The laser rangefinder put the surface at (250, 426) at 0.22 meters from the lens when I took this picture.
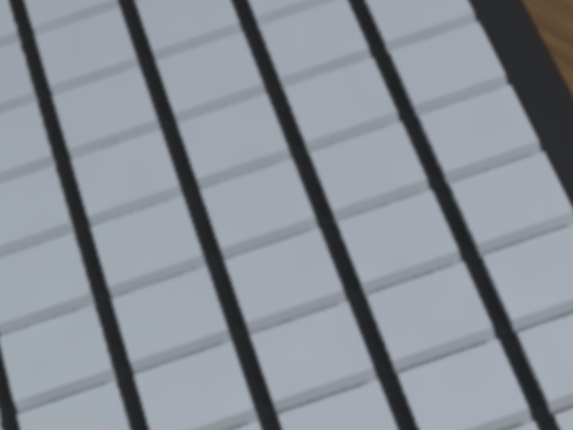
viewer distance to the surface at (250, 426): 0.22 meters
